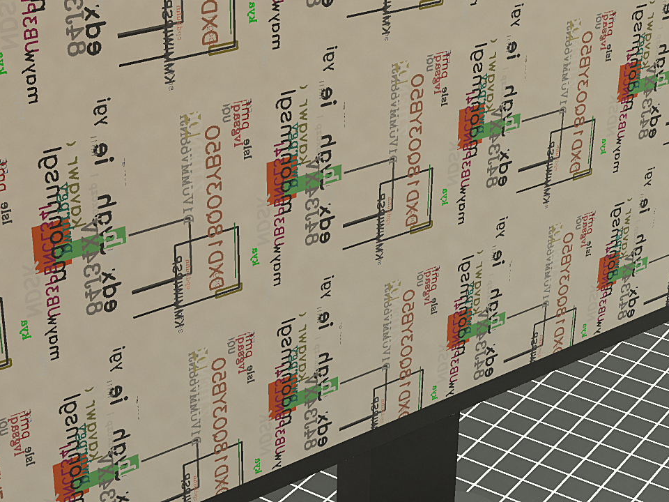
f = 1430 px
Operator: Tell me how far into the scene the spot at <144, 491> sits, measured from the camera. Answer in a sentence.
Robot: It's about 569 millimetres away.
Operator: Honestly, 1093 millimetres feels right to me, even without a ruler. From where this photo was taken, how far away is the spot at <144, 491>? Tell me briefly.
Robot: Depth: 569 millimetres.
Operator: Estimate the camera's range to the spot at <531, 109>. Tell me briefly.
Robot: Close to 628 millimetres.
